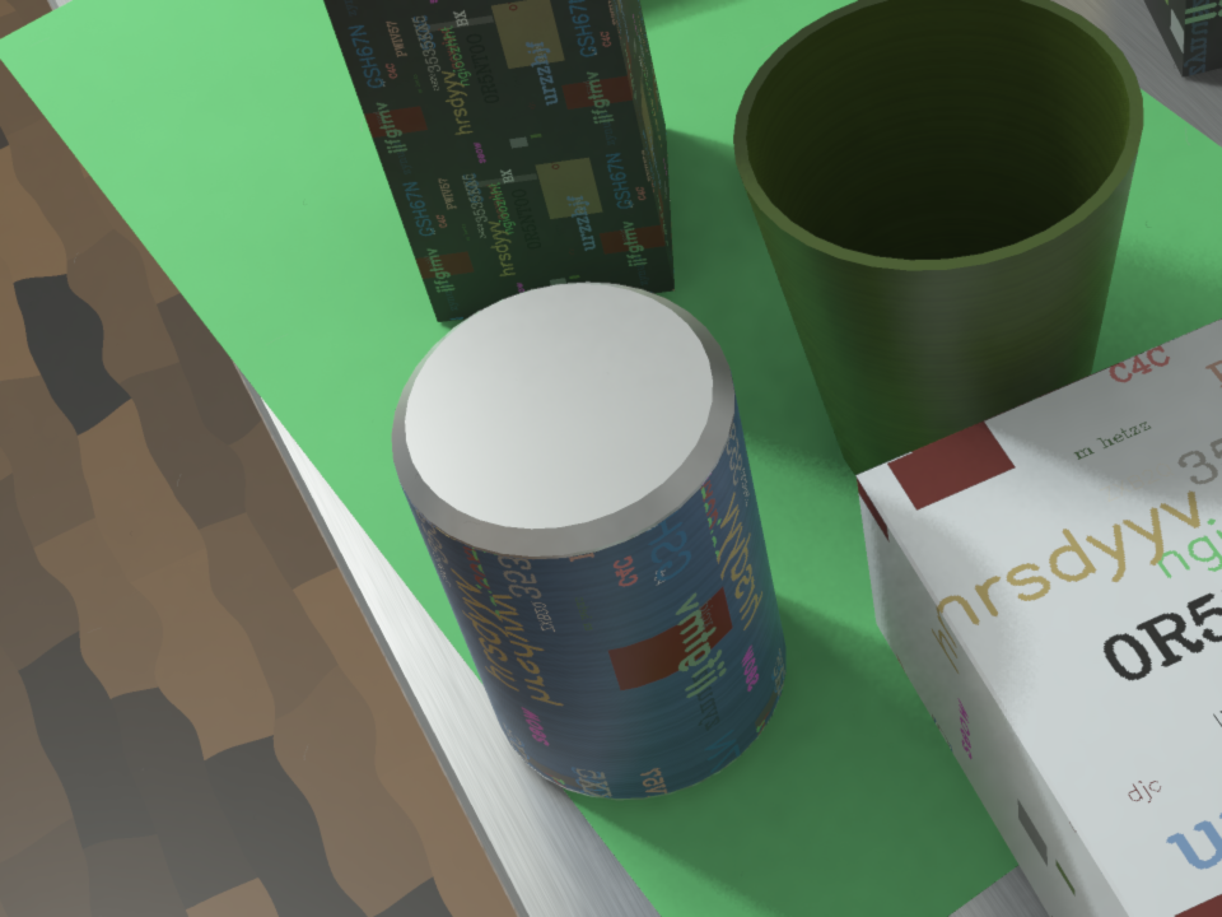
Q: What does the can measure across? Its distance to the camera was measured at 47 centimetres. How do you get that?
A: Distance from the camera = 47.0 cm (from the question)
Edges: (438, 574), (757, 510)
Size in the image = √((757 − 438)² + (574 − 510)²) = 325 px
Focal length ≈ 2160 px
Physical size = distance from the camera × size in the image / focal length = 47.0 × 325 / 2160 = 7.1 cm
